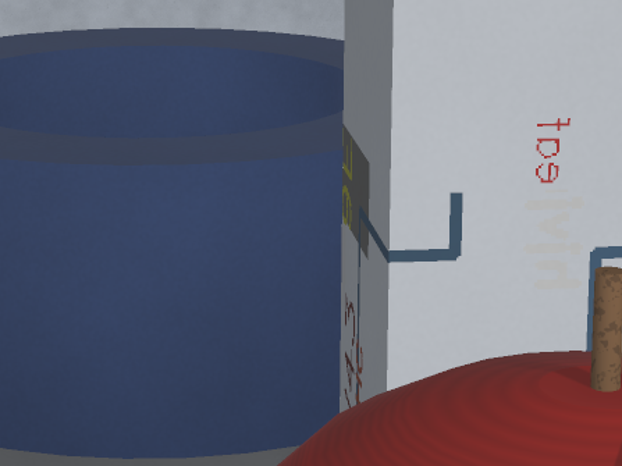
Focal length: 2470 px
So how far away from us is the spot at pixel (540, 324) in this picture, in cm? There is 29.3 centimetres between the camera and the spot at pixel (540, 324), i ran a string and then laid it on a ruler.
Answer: 29.3 cm
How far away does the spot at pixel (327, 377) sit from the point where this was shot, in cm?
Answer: 39.8 cm
